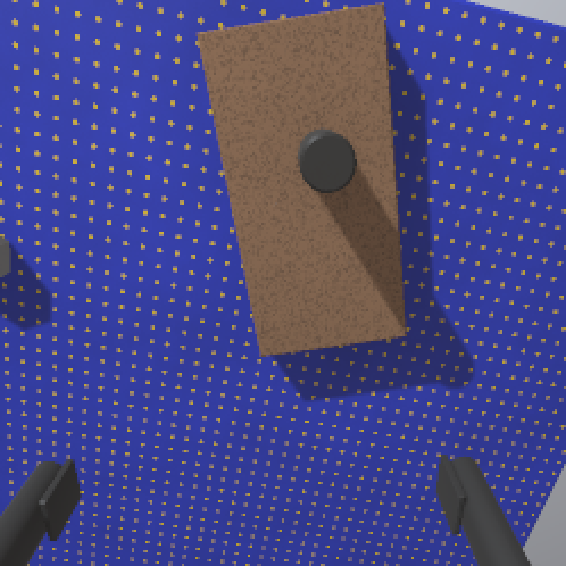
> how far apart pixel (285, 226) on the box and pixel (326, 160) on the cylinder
6.5 cm.
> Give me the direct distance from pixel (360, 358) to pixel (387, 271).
6.9 cm.
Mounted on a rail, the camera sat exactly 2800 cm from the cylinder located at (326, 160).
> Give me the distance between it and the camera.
I think there's been a mix-up: it looks like 24.4 cm, not 2800 cm.
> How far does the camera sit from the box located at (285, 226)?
30.2 cm.
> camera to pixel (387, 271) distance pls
30.8 cm.
